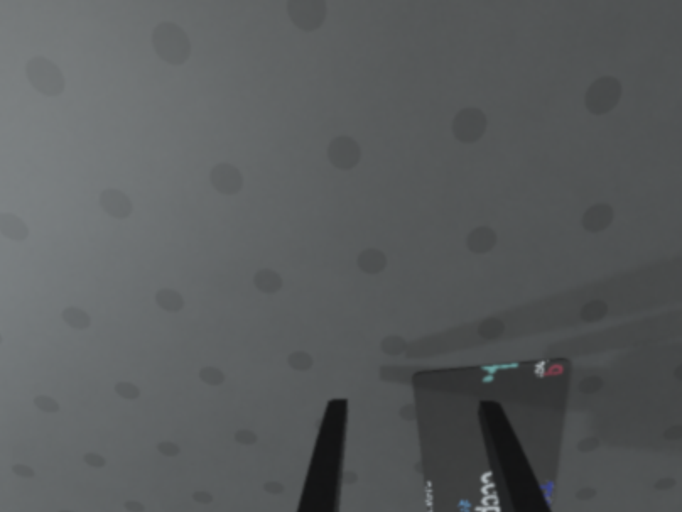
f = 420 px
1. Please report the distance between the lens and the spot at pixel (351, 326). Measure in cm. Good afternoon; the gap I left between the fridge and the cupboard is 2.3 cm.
Approximately 13.4 cm.
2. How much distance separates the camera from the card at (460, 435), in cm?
Approximately 15.2 cm.
